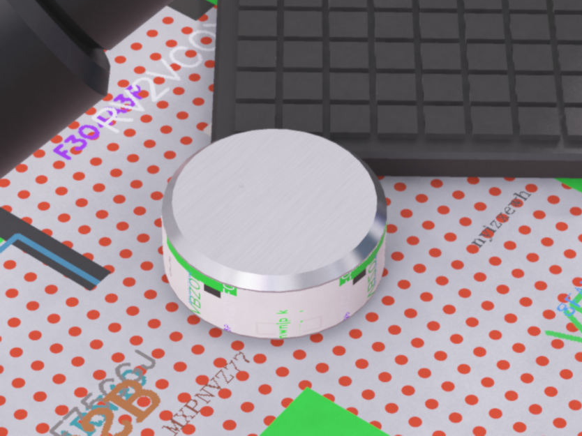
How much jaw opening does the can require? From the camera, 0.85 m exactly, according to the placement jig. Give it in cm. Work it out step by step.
Depth = 85.0 cm (as stated)
Opposite edges: (162, 234), (385, 234)
Size in the image = 385 − 162 = 223 px
Focal length ≈ 2280 px
Real size = depth × size in the image / focal length = 85.0 × 223 / 2280 = 8.3 cm
